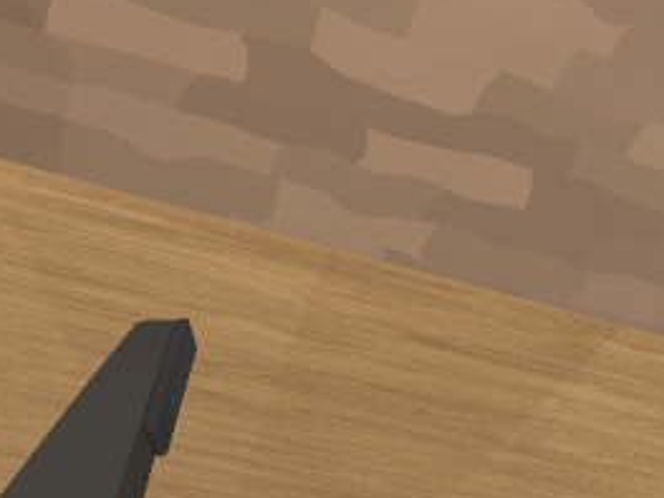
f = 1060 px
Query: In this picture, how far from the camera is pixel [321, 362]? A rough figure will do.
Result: 1.43m.
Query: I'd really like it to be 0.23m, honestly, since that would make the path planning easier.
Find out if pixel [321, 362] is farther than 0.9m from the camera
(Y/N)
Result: Y.
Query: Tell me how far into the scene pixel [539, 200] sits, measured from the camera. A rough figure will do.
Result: 0.4m.
